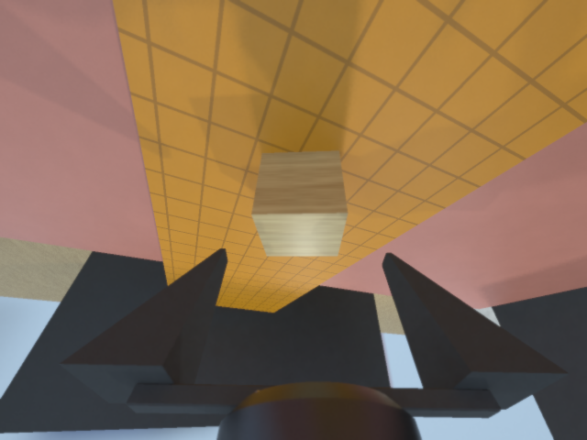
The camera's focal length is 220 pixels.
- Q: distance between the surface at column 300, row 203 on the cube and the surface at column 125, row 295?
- 22.9 inches
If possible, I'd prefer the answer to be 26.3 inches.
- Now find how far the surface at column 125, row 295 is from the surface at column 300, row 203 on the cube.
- 22.9 inches
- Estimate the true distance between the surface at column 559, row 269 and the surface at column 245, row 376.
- 22.5 inches
